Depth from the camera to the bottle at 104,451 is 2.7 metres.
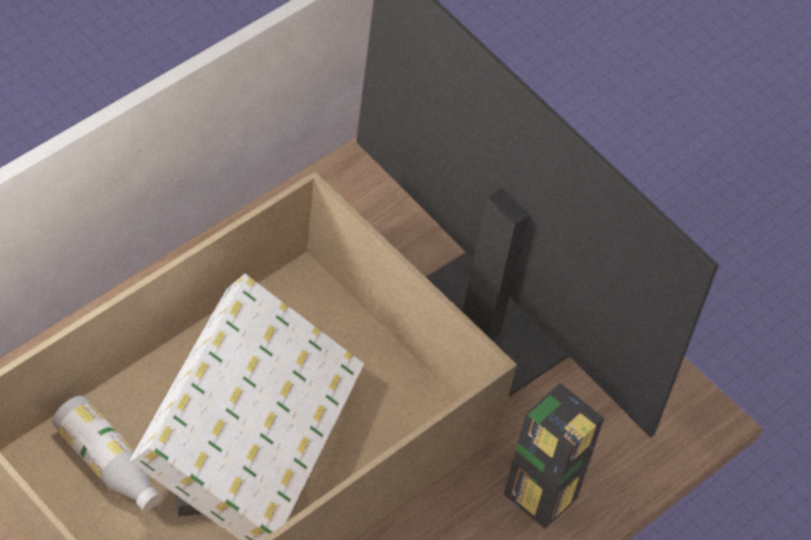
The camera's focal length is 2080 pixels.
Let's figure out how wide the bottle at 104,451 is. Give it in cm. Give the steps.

Depth = 270.0 cm (given)
Edges: (93, 470), (125, 440)
Size in the image = √((125 - 93)² + (470 - 440)²) = 44 px
Actual size = depth × size in the image / focal length = 270.0 × 44 / 2080 = 5.7 cm
